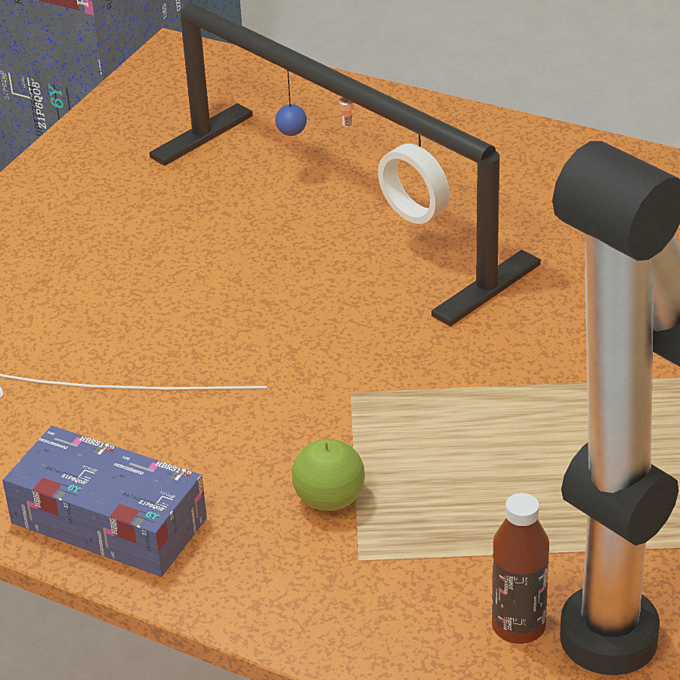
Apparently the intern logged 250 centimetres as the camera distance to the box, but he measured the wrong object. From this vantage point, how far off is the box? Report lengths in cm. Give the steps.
Actual size ≈ 11.1 cm
Edges: (86, 549), (122, 449)
Apparent size = √((122 - 86)² + (549 - 449)²) = 106 px
Focal length ≈ 1920 px
Depth = focal length · actual size / apparent size = 1920 · 11.1 / 106 = 201.1 cm
